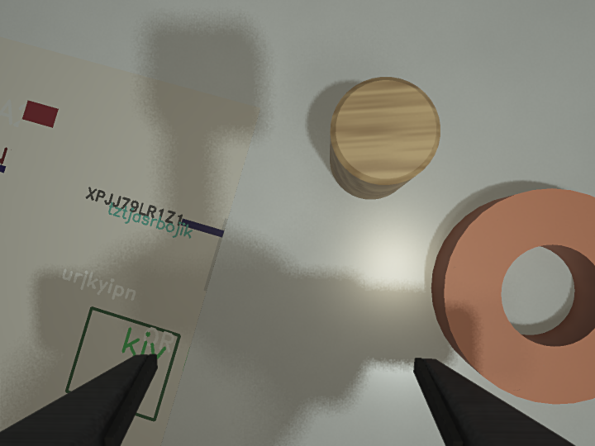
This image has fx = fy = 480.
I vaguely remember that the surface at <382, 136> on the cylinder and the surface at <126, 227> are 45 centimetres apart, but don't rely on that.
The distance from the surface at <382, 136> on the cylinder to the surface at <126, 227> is 10 centimetres.
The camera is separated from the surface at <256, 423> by 17 centimetres.
